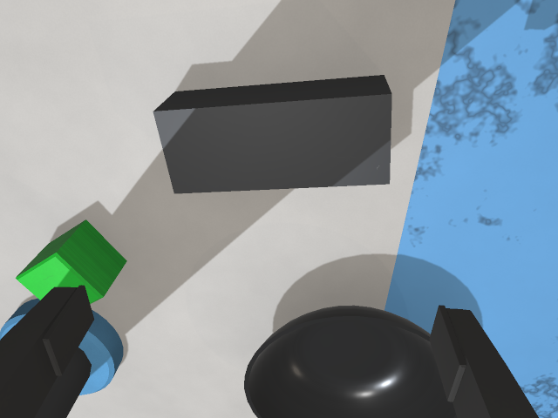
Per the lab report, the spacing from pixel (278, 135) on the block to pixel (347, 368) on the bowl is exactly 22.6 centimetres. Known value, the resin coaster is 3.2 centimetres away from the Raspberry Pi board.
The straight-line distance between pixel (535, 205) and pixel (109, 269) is 29 centimetres.
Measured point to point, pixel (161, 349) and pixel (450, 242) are 25.6 centimetres apart.
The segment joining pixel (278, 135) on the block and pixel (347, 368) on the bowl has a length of 22.6 centimetres.
